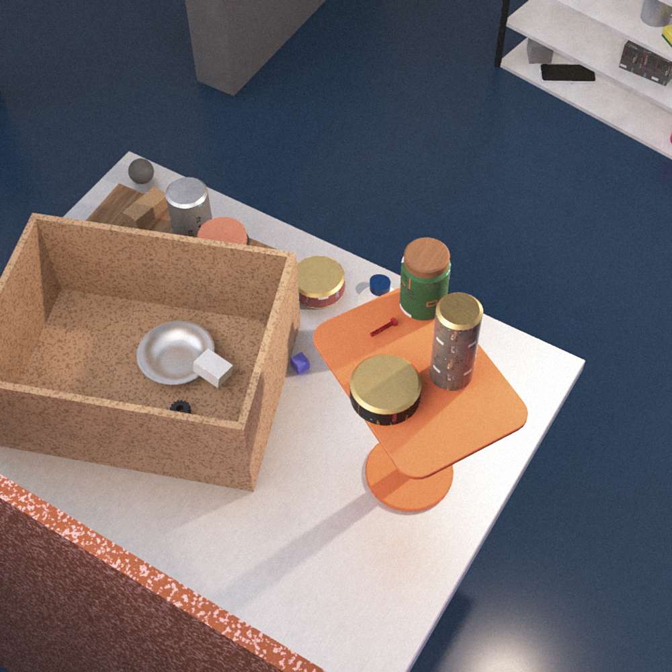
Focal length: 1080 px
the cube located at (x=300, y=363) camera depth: 1.62 m
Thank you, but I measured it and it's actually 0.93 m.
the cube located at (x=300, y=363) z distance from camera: 0.93 m
